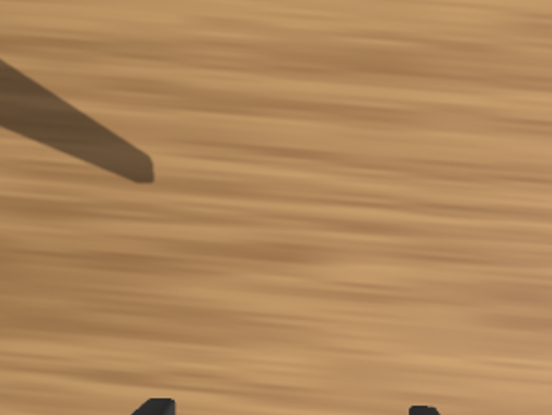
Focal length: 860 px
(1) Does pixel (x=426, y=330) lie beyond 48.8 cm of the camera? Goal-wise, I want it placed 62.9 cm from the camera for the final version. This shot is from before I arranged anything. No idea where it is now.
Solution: No.
